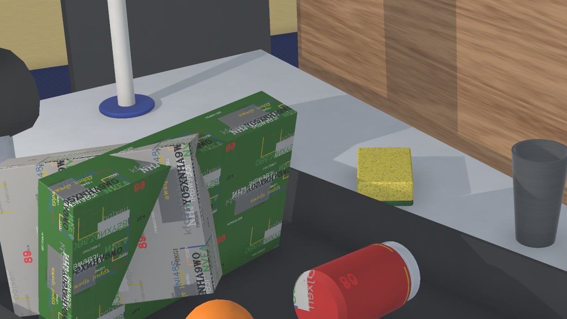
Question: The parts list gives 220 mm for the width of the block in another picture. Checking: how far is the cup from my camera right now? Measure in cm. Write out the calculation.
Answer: Real size: about 5.5 cm
Opposite edges: (513, 193), (563, 193)
Size in pixels = 563 - 513 = 50 px
Focal length: about 1100 px
Depth = focal length * real size / size in pixels = 1100 * 5.5 / 50 = 121.0 cm
